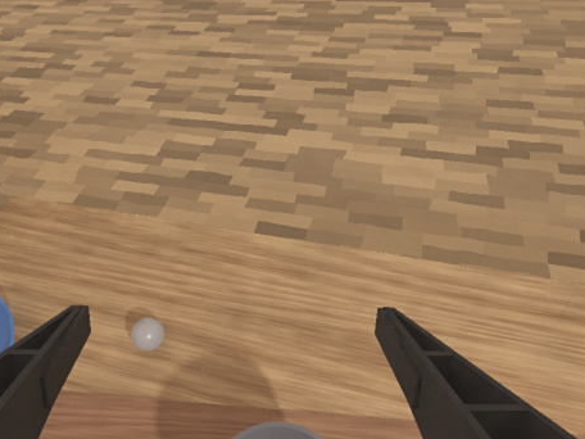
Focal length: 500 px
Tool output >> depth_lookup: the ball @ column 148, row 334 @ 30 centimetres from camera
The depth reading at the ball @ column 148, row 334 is 30 centimetres.
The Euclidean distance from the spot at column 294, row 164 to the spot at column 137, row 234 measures 76.6 centimetres.
